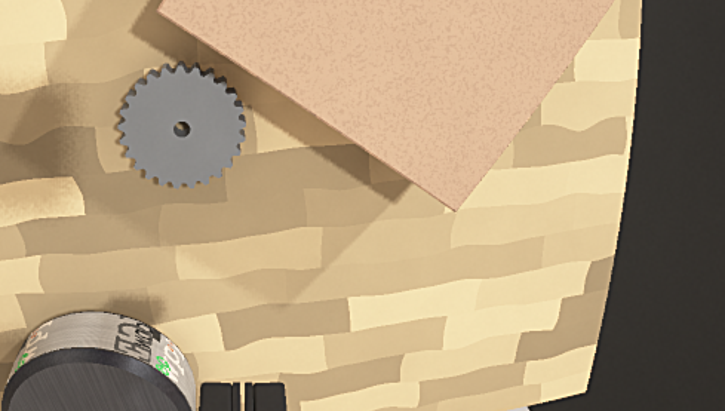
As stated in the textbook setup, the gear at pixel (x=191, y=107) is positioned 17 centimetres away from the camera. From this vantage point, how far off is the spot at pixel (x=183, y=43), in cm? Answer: 16.9 cm
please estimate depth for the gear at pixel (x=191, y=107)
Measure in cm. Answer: 17 cm
